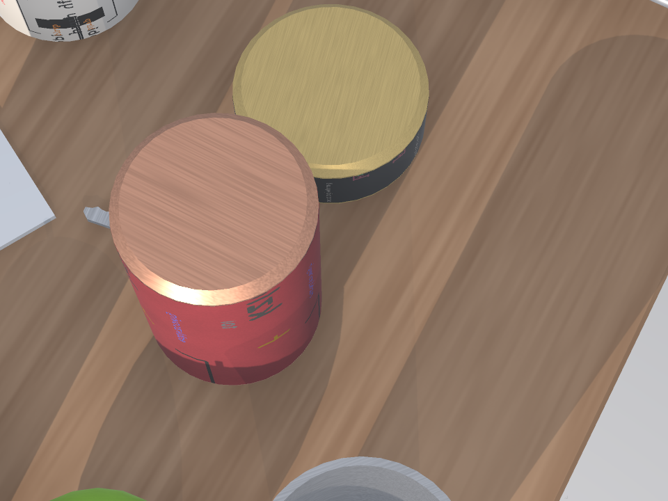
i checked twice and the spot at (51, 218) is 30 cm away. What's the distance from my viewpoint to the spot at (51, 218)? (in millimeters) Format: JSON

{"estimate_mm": 300}

